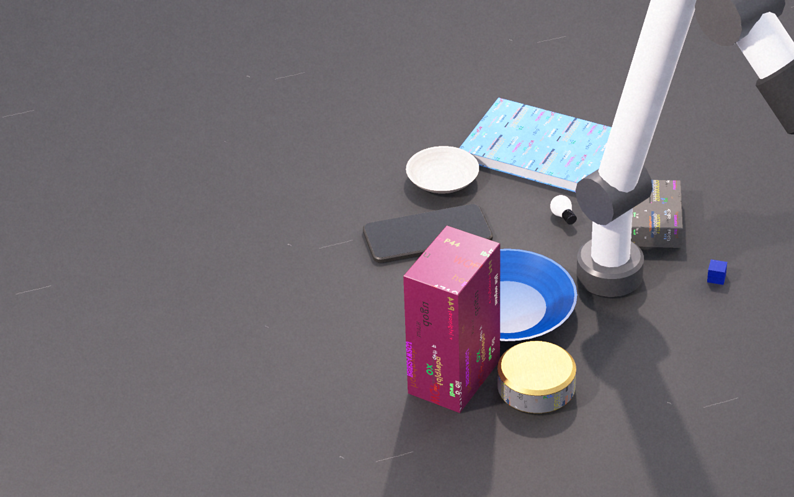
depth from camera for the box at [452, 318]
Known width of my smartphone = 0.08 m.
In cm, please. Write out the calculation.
Real span: about 19.8 cm
Opposite edges: (451, 227), (451, 409)
Apparent span = 409 - 227 = 182 px
Focal length: about 1970 px
Distance = focal length * real span / apparent span = 1970 * 19.8 / 182 = 214.3 cm
